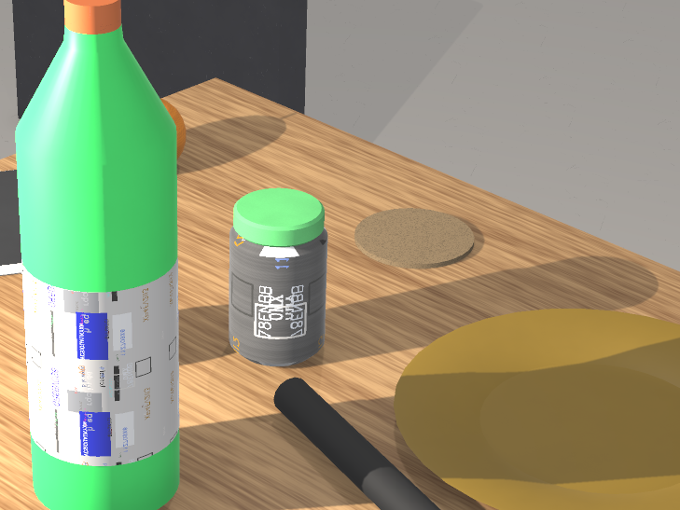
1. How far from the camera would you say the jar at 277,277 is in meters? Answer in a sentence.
The camera is 1.31 m from the jar at 277,277.
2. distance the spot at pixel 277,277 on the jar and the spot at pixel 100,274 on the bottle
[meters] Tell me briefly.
0.22 m
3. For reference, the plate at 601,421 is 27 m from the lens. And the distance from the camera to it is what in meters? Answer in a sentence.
That 27 m doesn't fit this picture. I'd estimate 1.29 m.
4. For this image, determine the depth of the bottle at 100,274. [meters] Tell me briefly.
1.11 m or so.
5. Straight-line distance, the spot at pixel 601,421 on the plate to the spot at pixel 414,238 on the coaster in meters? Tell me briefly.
0.27 m
